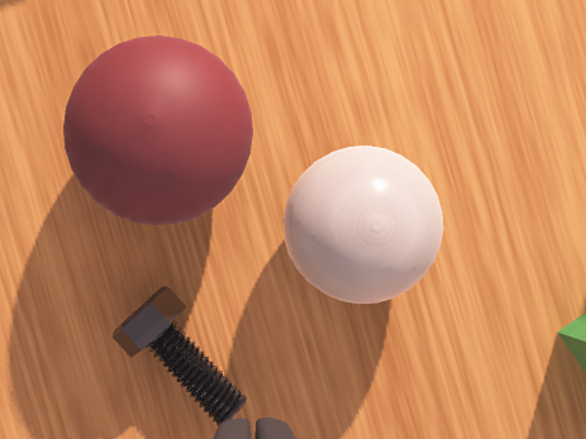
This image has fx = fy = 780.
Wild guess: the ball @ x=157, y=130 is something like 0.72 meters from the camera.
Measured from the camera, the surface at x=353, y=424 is 0.314 meters away.
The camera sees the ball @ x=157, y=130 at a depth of 0.241 meters.
